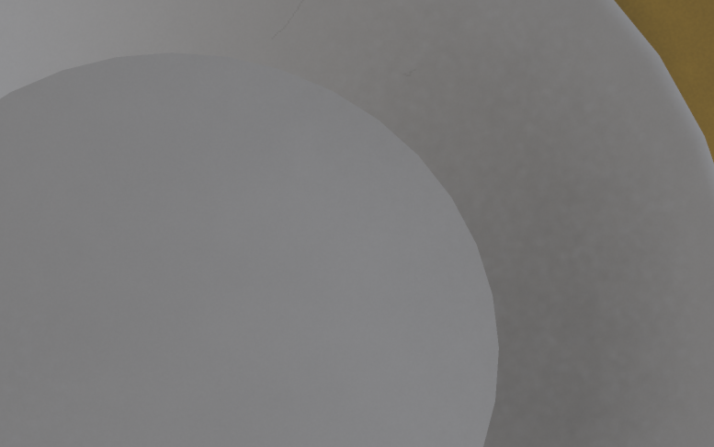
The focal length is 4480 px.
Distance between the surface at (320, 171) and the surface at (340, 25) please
About 35 millimetres
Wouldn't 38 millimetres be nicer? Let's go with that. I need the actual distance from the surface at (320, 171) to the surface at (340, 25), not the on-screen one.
About 35 millimetres
